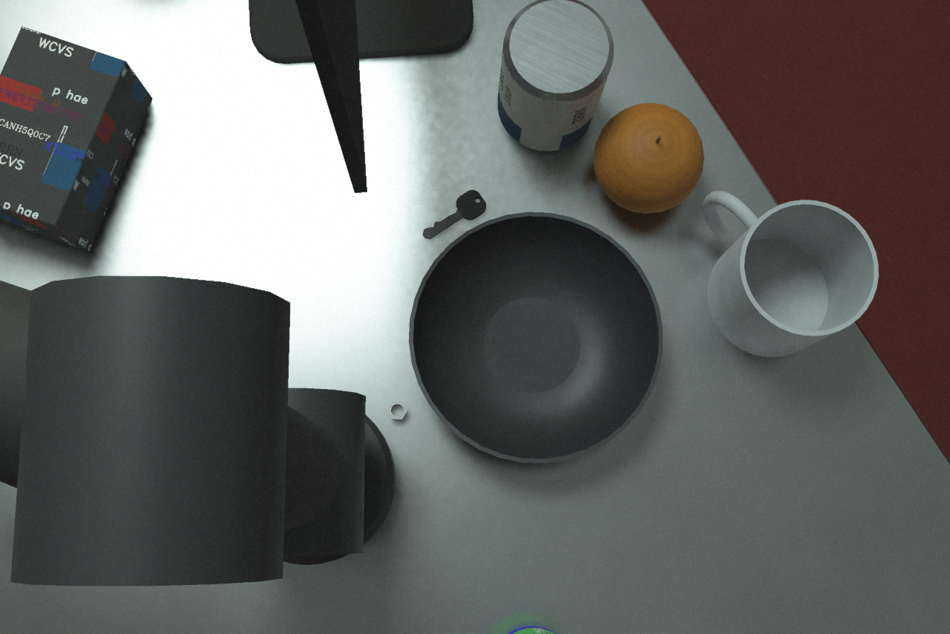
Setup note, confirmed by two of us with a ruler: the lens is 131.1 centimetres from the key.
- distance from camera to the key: 131.1 centimetres.
